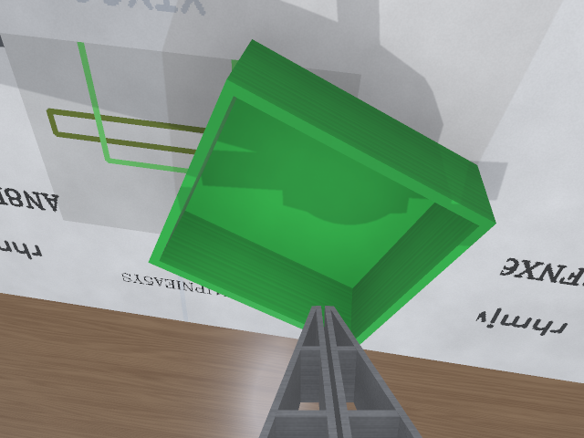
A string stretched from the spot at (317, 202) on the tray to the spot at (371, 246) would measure 1.6 inches.
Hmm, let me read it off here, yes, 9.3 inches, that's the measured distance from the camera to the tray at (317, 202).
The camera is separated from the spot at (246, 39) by 7.5 inches.
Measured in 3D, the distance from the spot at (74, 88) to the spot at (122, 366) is 9.7 inches.
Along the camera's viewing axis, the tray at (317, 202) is 9.3 inches out.
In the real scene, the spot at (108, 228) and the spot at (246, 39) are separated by 5.9 inches, point to point.
